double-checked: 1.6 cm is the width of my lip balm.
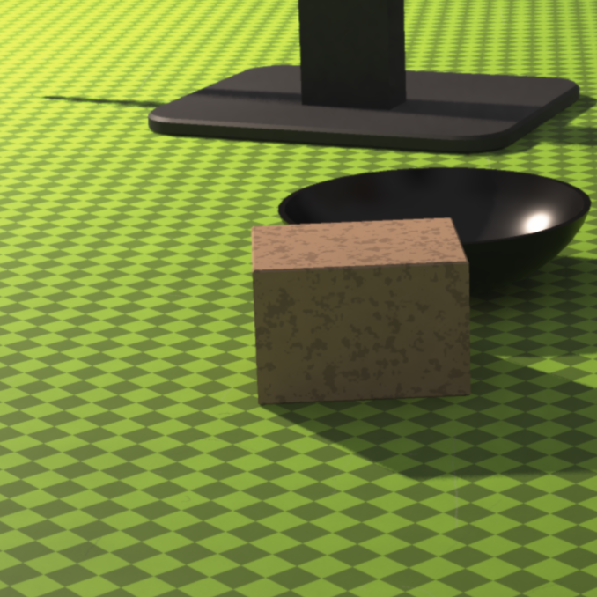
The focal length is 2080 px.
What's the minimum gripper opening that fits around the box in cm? 7.6
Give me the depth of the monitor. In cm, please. 118.3
